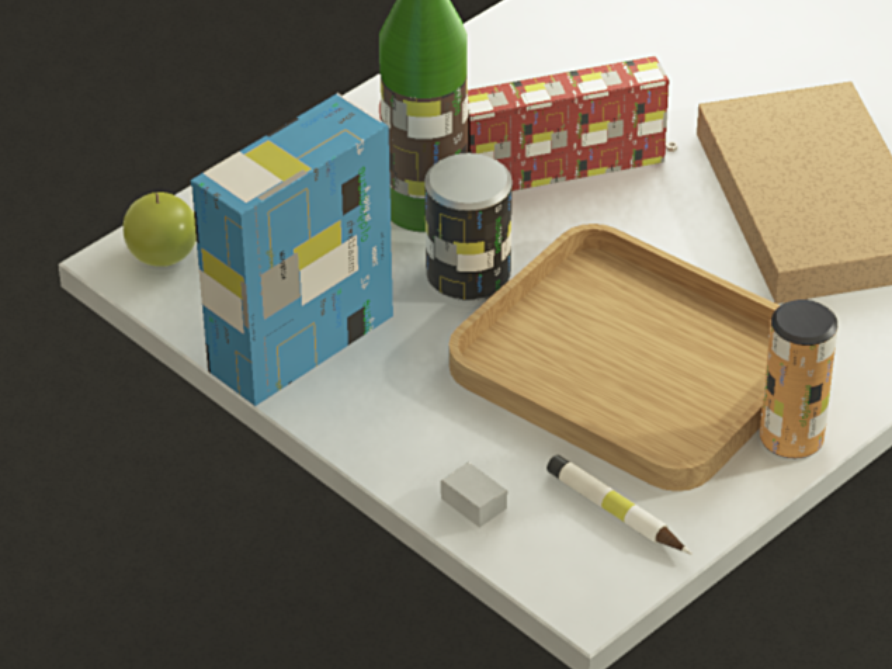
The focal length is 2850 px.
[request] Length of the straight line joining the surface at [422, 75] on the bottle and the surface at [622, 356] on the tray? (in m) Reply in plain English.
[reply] That's roughly 0.29 m.
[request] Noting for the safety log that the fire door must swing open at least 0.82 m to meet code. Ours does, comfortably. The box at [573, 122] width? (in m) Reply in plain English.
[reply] Close to 0.1 m.
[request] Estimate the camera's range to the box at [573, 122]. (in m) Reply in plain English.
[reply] About 2.54 m from the camera.
